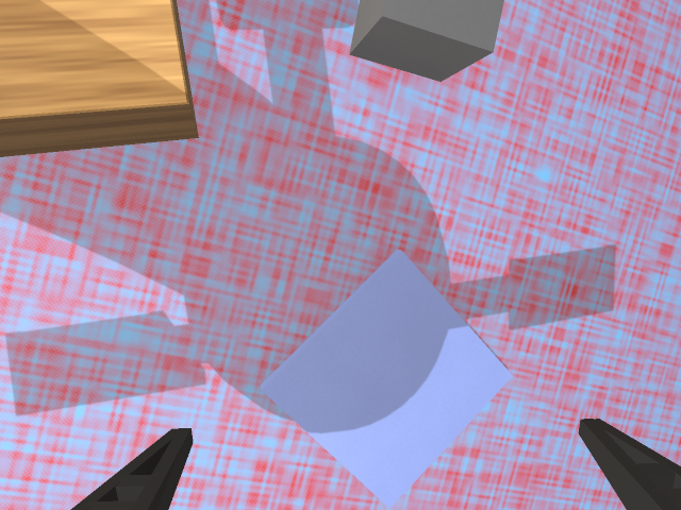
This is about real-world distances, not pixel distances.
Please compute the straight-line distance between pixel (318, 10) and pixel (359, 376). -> about 11.1 cm
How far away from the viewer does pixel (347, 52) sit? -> about 14.5 cm
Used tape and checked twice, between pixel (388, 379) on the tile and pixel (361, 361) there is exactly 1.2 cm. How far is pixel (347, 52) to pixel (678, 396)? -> about 19 cm
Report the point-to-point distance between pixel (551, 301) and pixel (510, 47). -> about 9.2 cm
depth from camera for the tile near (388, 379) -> about 16.4 cm
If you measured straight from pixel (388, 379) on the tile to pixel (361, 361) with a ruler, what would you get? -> 1.2 cm
